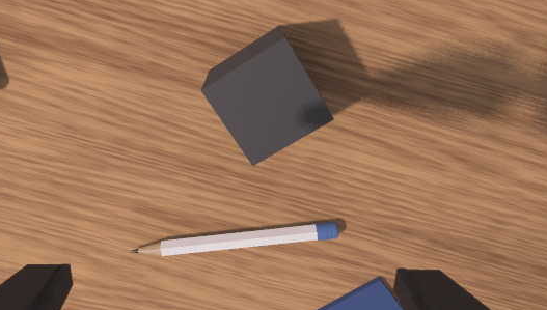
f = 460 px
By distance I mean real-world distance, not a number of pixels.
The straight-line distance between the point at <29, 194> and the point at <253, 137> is 14.1 centimeters.
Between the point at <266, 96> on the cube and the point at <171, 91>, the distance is 6.3 centimeters.
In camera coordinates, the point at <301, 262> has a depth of 27.2 centimeters.
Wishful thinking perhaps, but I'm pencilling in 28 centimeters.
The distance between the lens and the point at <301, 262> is 27.2 centimeters.
